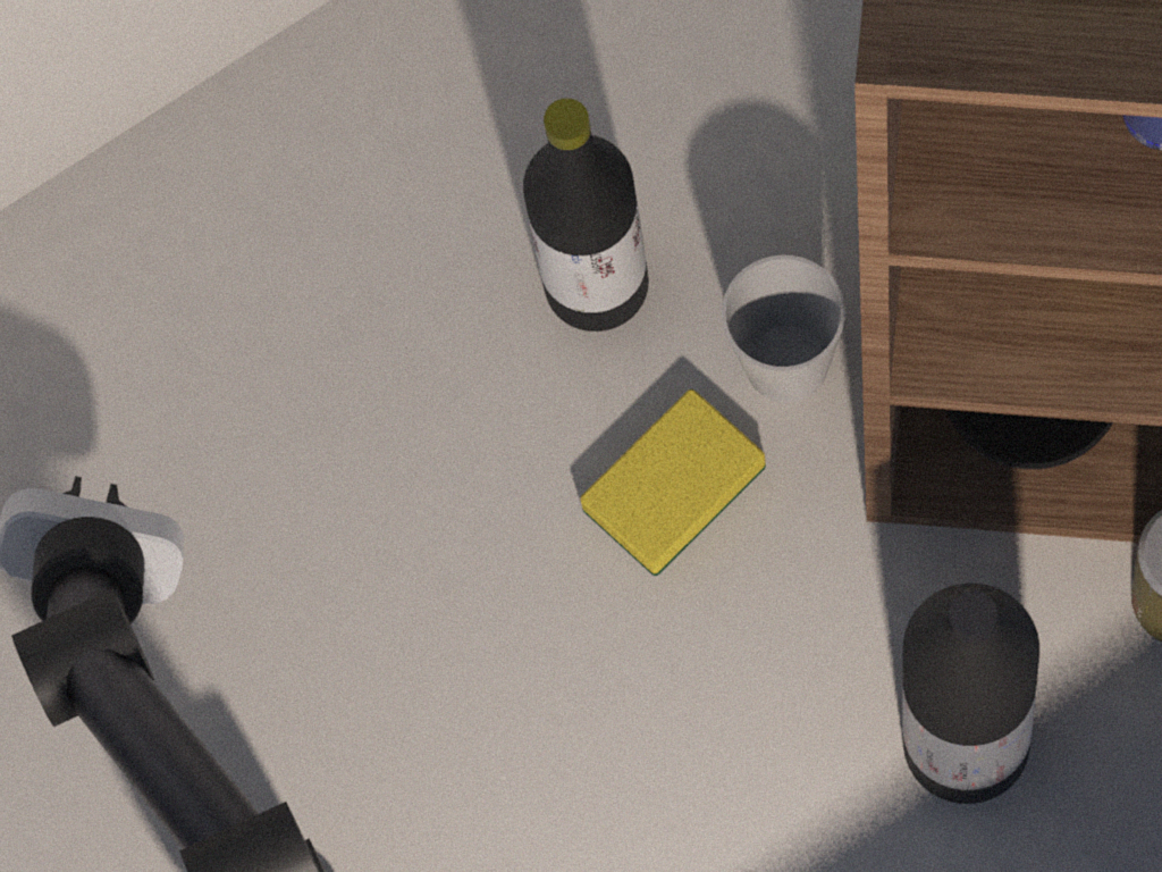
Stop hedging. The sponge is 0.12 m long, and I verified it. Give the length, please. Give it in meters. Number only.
0.12
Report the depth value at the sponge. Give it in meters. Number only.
3.18
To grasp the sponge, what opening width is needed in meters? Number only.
0.08
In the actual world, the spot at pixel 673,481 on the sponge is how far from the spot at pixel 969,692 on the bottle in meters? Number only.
0.38
